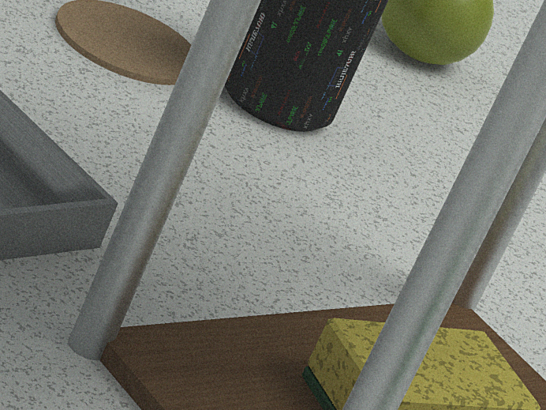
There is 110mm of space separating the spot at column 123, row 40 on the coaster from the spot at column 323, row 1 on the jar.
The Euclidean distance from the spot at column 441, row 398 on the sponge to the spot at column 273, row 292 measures 125mm.
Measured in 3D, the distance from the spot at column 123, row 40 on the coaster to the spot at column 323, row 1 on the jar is 110mm.
